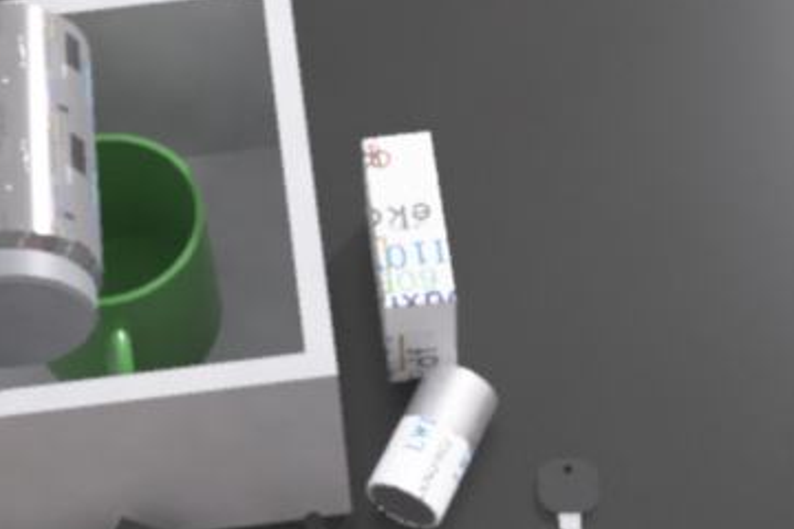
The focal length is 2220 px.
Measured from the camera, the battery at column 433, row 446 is 91.5 centimeters away.
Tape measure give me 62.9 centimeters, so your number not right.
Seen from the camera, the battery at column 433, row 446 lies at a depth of 62.9 centimeters.
